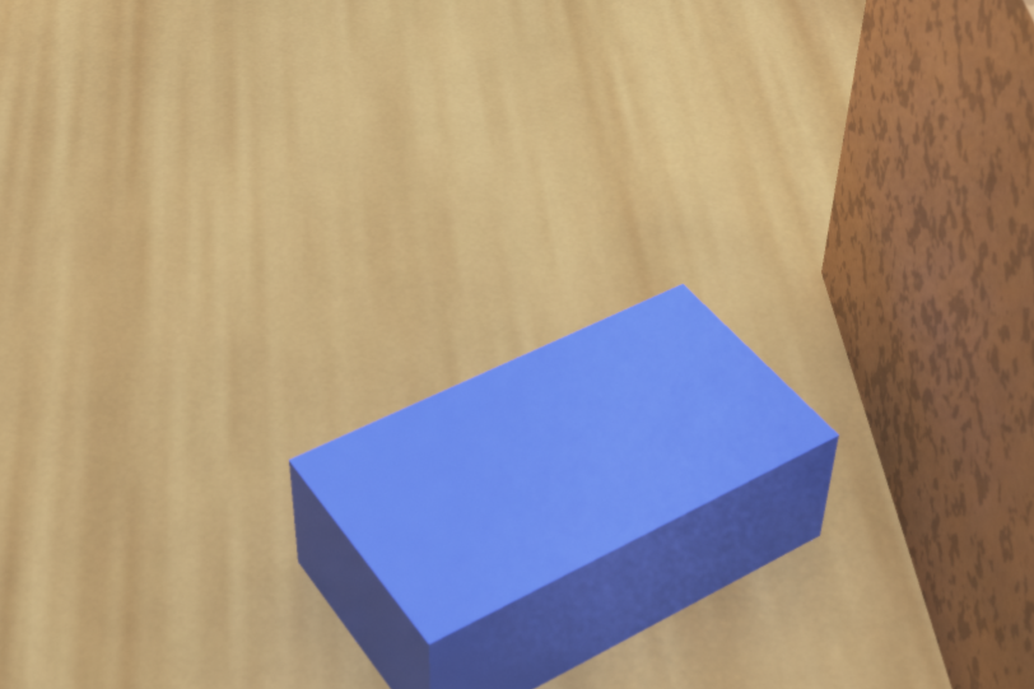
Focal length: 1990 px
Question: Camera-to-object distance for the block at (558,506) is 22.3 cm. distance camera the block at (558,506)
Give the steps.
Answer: Distance ≈ 22.3 cm, as given
Answer: 22.3 cm
